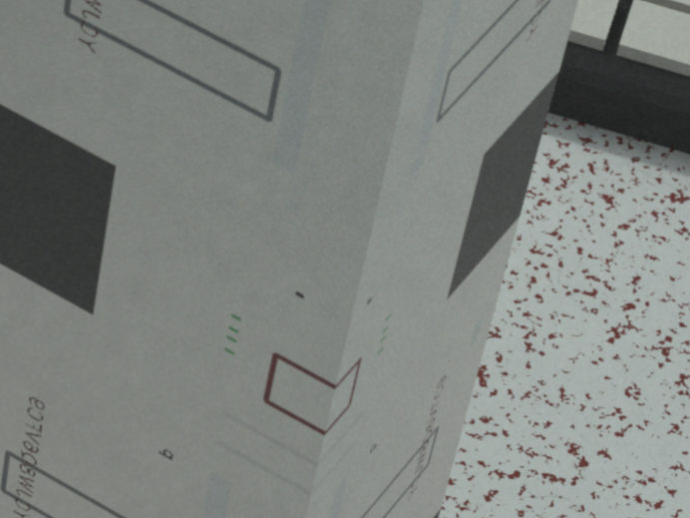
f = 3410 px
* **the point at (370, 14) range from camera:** 0.469 m
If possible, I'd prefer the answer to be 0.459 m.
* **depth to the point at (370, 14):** 0.469 m
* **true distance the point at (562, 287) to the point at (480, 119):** 0.167 m
